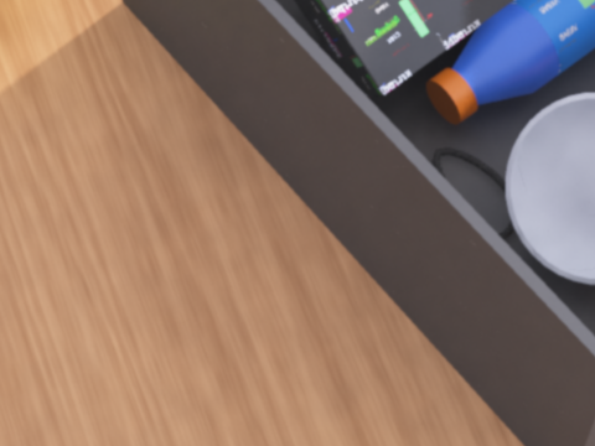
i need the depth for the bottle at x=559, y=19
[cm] Approximately 100.7 cm.
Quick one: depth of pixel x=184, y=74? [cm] Approximately 105.6 cm.
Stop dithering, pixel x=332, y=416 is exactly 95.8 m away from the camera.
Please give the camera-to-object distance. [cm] It looks closer to 95.8 cm, so I'd double-check that 95.8 m.
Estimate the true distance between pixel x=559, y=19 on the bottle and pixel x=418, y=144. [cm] Approximately 10.8 cm.
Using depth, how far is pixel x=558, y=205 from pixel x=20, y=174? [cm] Approximately 30.9 cm.
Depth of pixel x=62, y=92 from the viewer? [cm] Approximately 105.2 cm.
